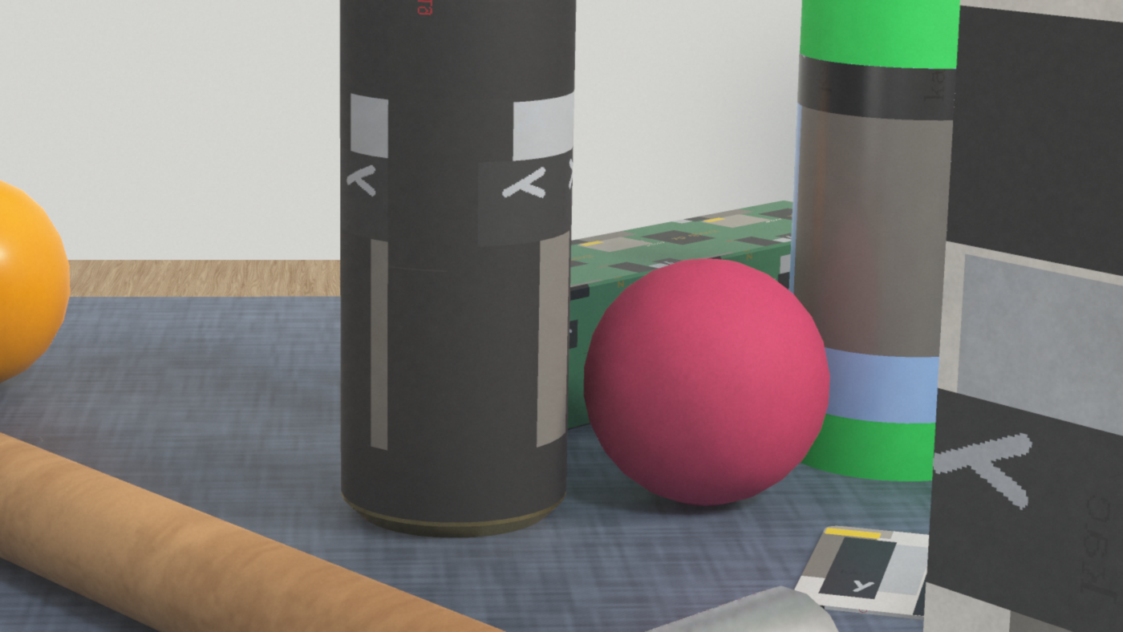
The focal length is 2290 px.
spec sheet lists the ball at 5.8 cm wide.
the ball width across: 5.8 cm
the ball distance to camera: 52.6 cm
